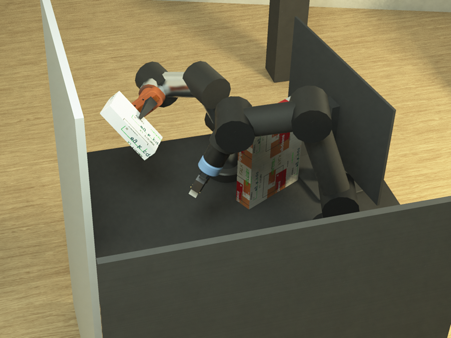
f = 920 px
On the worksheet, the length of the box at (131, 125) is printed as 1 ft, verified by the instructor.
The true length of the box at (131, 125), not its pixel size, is 1 ft.
